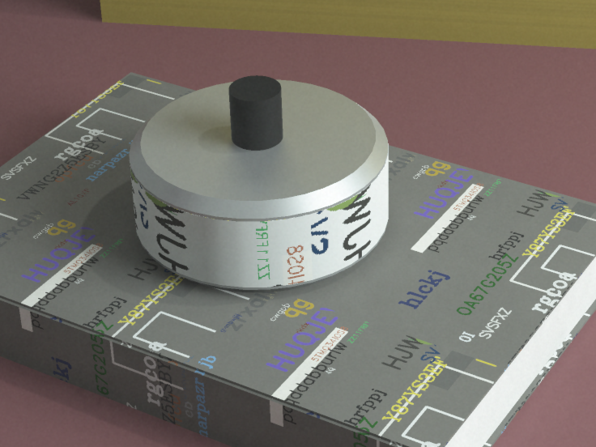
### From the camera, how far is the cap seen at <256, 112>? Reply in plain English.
The depth at the cap seen at <256, 112> is 54.6 centimeters.

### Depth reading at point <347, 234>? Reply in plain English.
The distance between the lens and point <347, 234> is 54.5 centimeters.

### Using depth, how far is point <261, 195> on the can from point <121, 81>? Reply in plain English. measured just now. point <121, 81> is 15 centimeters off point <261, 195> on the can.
From point <261, 195> on the can to point <121, 81> it is 15 centimeters.

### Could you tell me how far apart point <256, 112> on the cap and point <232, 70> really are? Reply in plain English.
From point <256, 112> on the cap to point <232, 70> it is 17.7 centimeters.

